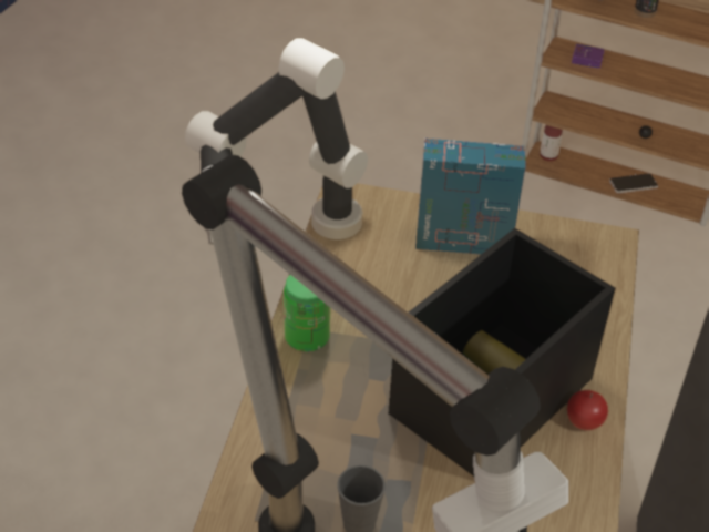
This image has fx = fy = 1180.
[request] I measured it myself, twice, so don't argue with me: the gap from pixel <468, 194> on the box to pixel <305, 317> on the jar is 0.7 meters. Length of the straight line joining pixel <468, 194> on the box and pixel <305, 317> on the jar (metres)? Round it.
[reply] 0.7 meters
